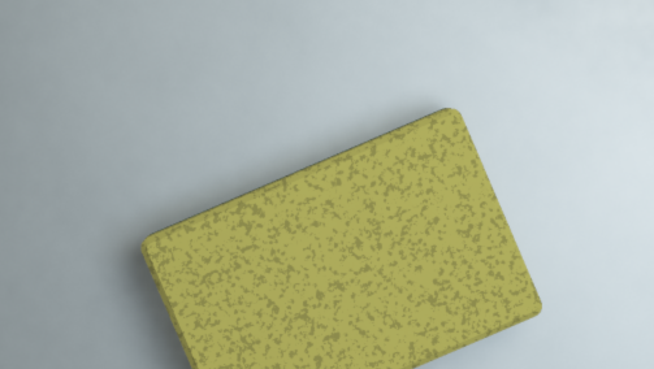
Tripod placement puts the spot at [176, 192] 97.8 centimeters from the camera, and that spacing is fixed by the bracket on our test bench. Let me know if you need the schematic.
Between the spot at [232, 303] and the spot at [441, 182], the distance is 9 centimeters.
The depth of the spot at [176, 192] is 97.8 centimeters.
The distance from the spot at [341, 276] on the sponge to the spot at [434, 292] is 3.6 centimeters.
